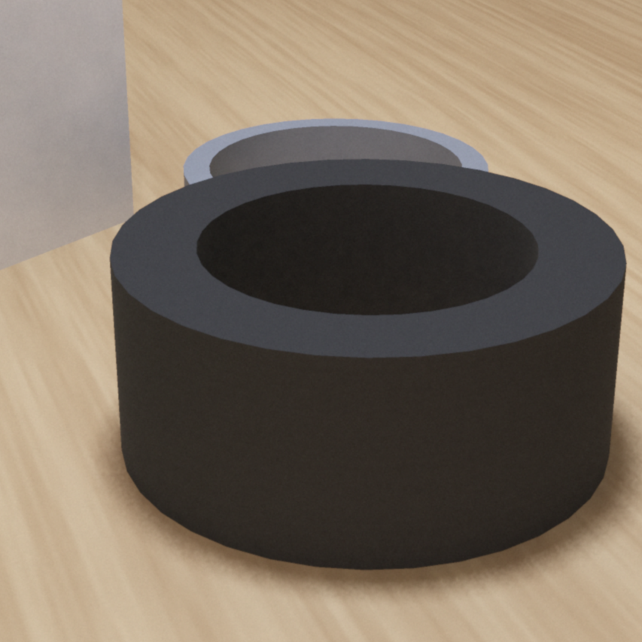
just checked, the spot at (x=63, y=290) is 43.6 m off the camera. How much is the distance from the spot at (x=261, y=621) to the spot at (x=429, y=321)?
That's roughly 6.7 cm.
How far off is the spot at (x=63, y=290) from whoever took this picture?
I think there's been a mix-up: it looks like 43.6 cm, not 43.6 m.
